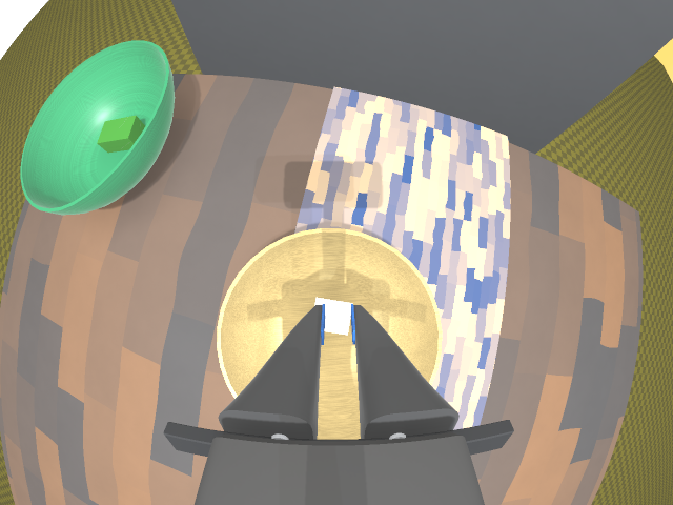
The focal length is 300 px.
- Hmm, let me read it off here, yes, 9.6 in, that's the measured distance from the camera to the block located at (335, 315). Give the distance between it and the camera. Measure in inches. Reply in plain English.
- Measured from the camera, the block located at (335, 315) is 9.6 in away.
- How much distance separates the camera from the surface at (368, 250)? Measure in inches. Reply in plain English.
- Measured from the camera, the surface at (368, 250) is 10.1 in away.
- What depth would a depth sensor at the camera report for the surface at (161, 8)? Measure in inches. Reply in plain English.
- Measured from the camera, the surface at (161, 8) is 62.8 in away.
